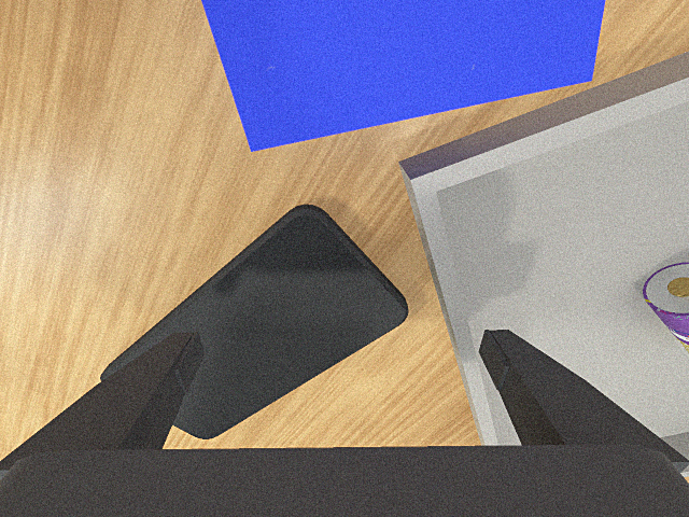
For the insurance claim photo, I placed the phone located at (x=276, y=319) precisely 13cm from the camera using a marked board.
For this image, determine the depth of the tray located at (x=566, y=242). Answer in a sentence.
It's 12cm away.

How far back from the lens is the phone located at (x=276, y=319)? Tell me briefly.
13cm, going by the figure you gave.

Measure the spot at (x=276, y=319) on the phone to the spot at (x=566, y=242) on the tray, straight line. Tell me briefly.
11.4cm

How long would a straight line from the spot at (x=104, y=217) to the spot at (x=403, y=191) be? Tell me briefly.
Straight line: 10.5cm.

